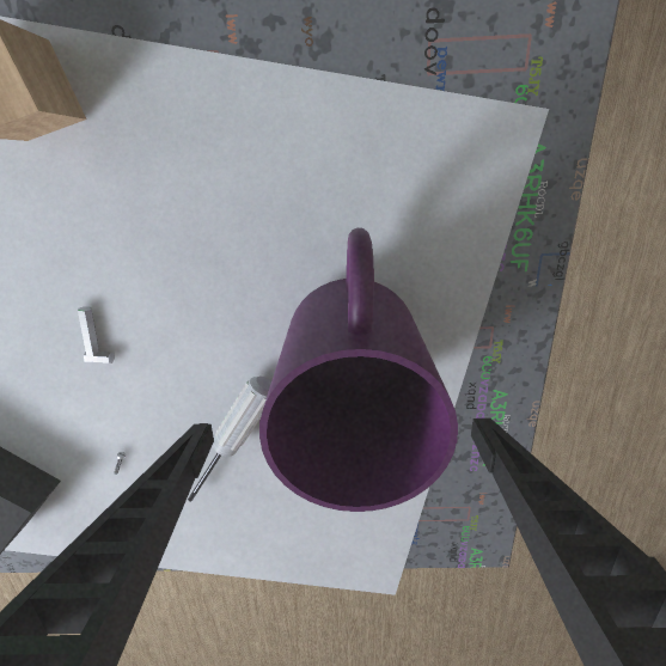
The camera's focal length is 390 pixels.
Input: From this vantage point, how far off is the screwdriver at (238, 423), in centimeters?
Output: 25.5cm
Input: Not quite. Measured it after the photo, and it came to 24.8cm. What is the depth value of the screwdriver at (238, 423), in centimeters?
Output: 24.8cm
